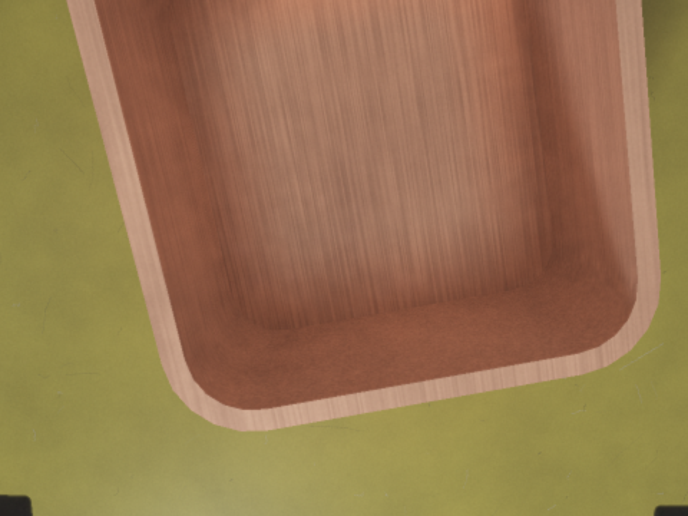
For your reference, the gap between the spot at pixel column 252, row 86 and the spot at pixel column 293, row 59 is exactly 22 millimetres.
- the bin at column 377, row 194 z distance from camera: 288 millimetres
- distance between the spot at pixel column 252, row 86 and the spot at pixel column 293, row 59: 22 millimetres
